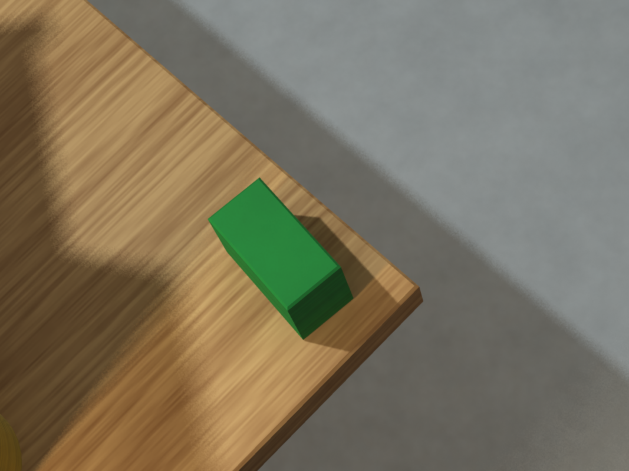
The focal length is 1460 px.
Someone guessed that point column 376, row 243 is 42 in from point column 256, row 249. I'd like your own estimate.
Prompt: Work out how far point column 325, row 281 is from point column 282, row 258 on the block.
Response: ~1.1 in.

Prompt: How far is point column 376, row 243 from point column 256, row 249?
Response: ~38.5 in.

